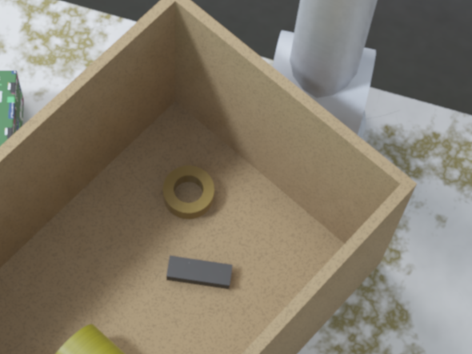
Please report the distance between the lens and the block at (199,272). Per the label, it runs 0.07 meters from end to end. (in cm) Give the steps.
Real span ≈ 7.0 cm, as given
Edge pixels: (167, 267), (230, 277)
Apparent span = √((230 − 167)² + (277 − 267)²) = 64 px
Focal length ≈ 1250 px
Depth = focal length × real span / apparent span = 1250 × 7.0 / 64 = 136.7 cm
